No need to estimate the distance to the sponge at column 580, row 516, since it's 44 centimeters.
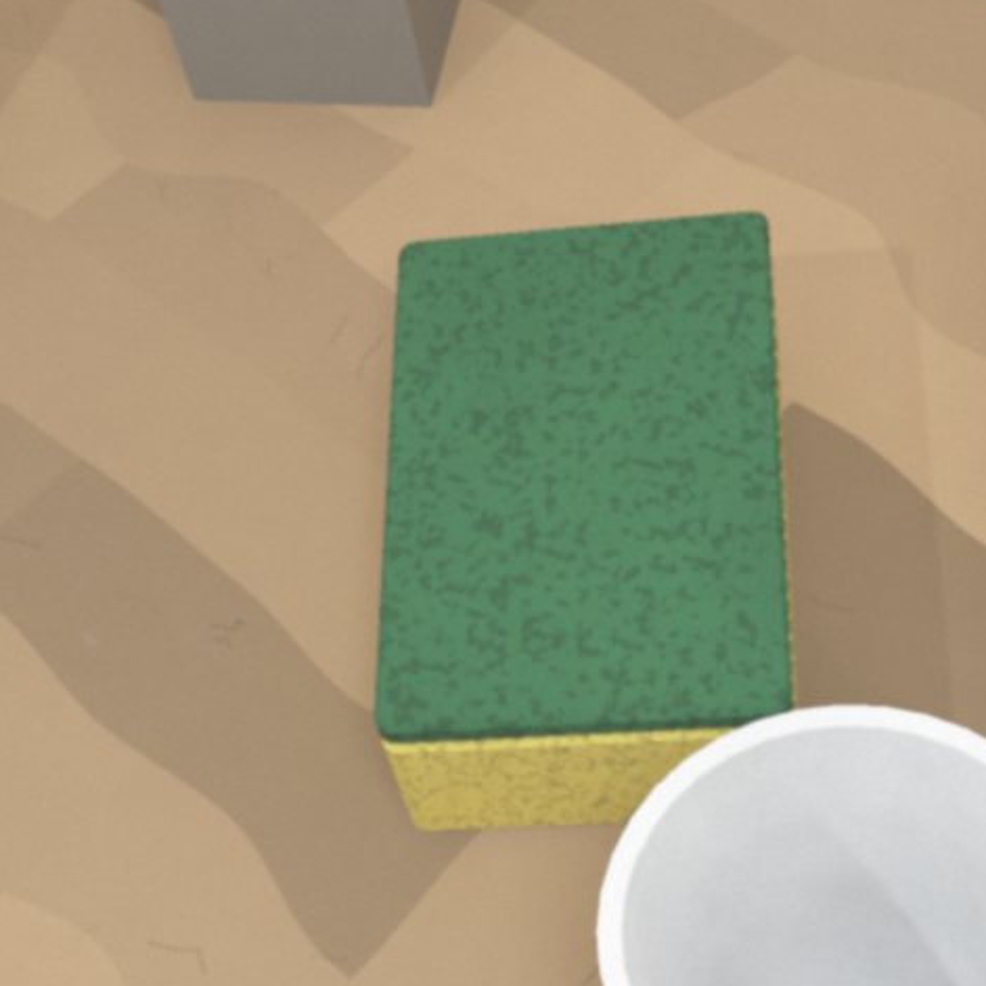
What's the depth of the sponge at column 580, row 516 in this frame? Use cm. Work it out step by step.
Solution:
Distance: about 44.0 cm (from the question)
No estimate is needed, so the answer is 44.0 cm.
